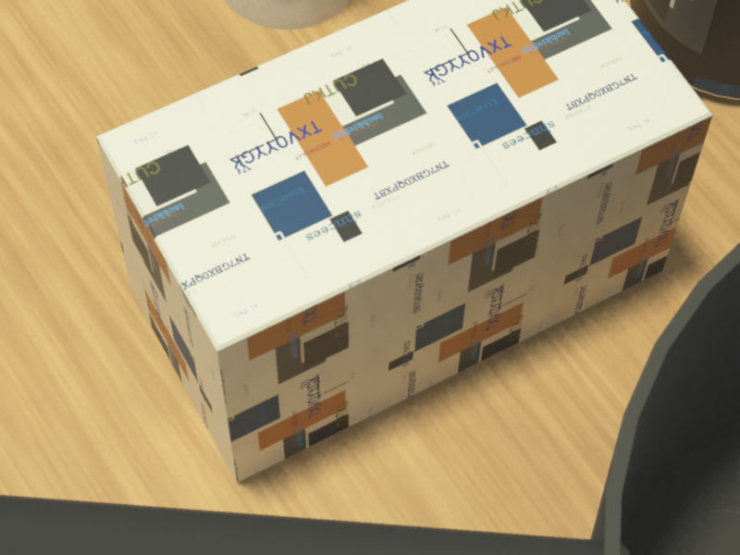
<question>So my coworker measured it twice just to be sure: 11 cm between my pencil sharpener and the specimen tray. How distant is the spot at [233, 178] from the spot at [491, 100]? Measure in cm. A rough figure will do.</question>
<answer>7 cm</answer>
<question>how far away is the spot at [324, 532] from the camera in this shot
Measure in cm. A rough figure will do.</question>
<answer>33 cm</answer>
